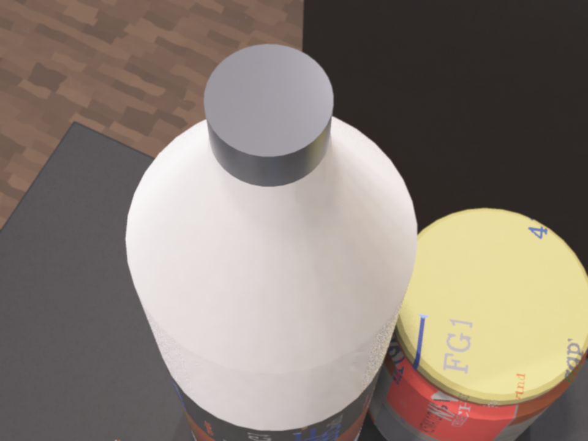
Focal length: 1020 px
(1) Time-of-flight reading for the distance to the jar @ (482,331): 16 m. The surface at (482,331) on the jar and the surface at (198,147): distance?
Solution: 7 inches
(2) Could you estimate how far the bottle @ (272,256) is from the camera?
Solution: 10.3 inches
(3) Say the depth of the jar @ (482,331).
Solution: About 15.7 inches, going by the photo. Is 16 m a typo?
